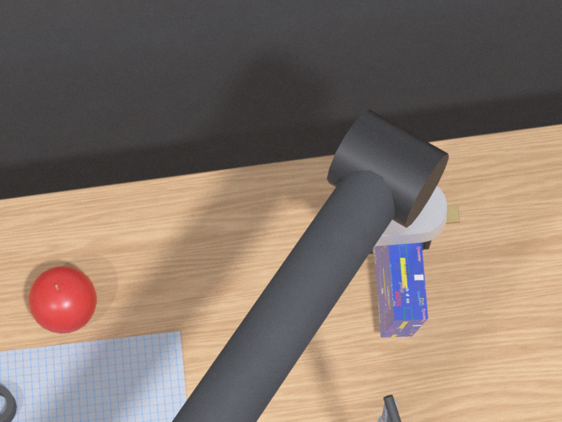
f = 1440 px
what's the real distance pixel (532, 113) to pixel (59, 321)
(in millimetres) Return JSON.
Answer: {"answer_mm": 932}
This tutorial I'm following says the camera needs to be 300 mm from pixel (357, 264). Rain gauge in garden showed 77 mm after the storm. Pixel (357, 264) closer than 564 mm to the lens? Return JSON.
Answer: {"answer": false}
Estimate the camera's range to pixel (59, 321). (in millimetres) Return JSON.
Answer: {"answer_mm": 1628}
